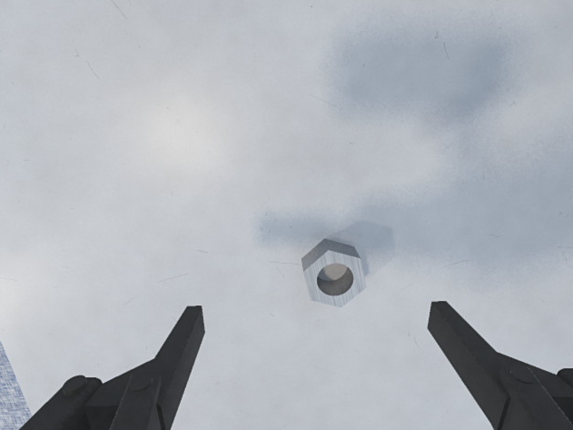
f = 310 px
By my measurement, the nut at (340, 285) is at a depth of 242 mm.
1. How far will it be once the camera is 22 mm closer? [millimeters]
That comes to 220 mm.
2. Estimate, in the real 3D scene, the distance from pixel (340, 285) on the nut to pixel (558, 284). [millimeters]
As the crow flies, pixel (340, 285) on the nut to pixel (558, 284) is 183 mm.
